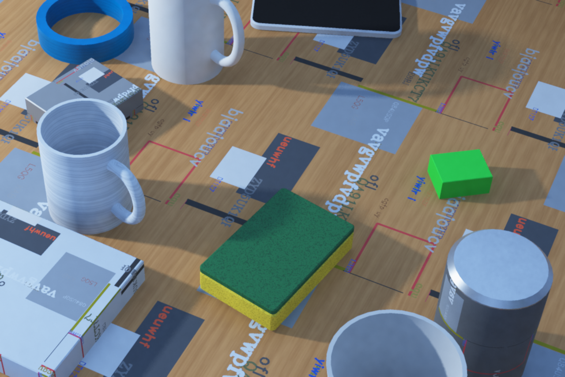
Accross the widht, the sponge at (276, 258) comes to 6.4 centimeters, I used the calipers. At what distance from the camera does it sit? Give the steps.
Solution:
Real span ≈ 6.4 cm (given)
Endpoints: (243, 224), (312, 289)
Apparent span = √((312 − 243)² + (289 − 224)²) = 95 px
Focal length ≈ 1120 px
Depth = focal length × real span ÷ apparent span = 1120 × 6.4 ÷ 95 = 75.5 cm
